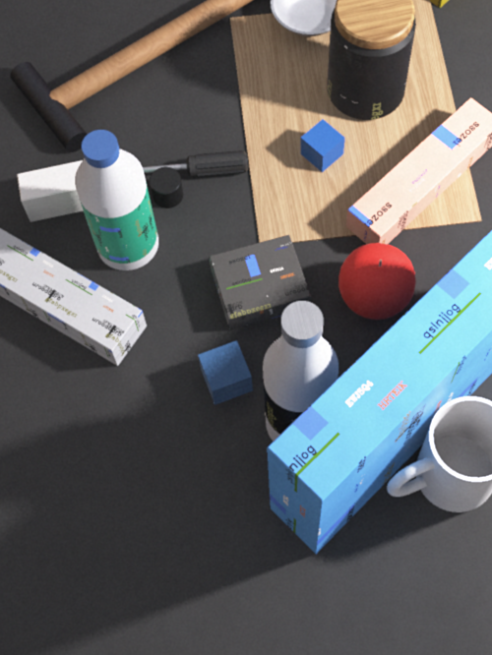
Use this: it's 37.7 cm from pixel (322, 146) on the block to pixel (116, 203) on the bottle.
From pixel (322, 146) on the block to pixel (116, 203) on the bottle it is 37.7 cm.
